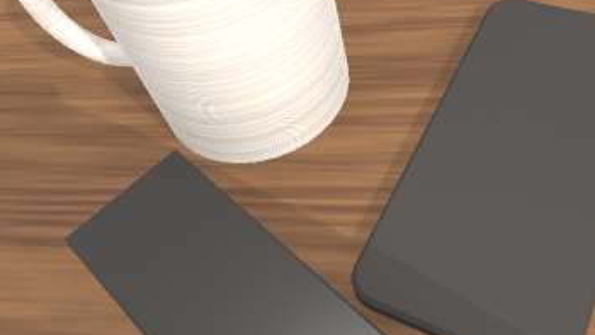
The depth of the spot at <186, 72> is 19.4 centimeters.
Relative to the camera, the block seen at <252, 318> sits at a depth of 15.4 centimeters.
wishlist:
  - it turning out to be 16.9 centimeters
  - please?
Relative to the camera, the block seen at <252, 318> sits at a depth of 15.4 centimeters.
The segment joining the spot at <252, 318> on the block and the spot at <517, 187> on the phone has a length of 10 centimeters.
